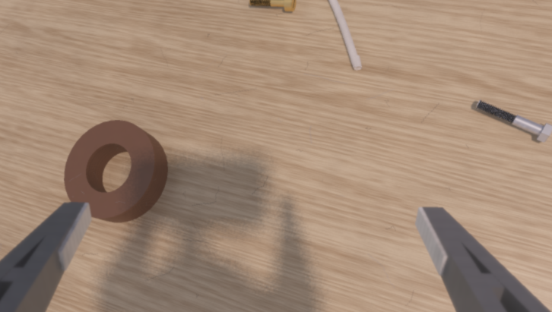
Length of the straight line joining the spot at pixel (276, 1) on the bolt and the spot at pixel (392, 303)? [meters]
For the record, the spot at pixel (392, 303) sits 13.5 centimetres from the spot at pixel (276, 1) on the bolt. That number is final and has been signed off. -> Based on your figure, 0.135 m.
